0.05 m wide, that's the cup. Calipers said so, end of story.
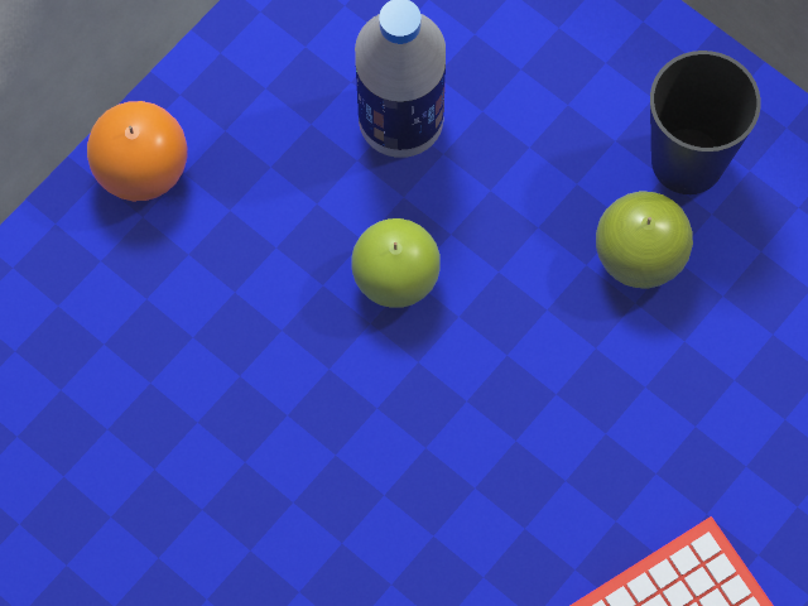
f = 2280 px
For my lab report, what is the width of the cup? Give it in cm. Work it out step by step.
Physical size = 5.0 cm (as stated)
No estimate is needed, so the answer is 5.0 cm.
